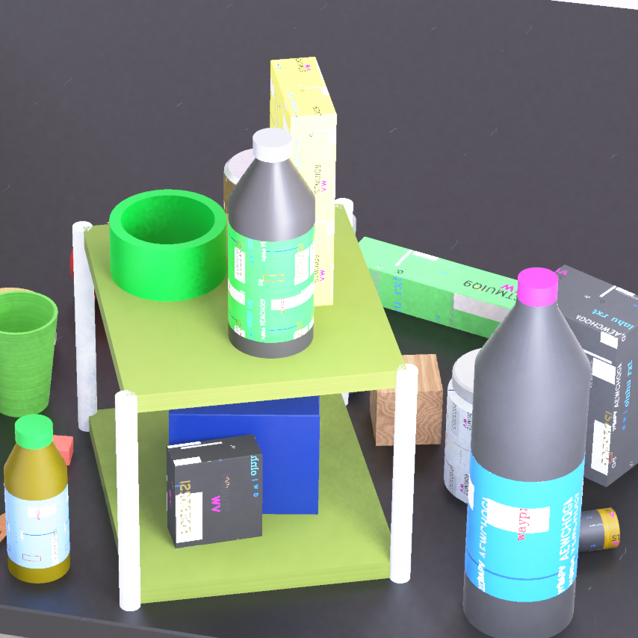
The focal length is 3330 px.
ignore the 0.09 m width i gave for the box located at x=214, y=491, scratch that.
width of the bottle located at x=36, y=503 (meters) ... 0.05
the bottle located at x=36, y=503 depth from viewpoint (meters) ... 2.64
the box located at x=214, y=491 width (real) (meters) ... 0.08
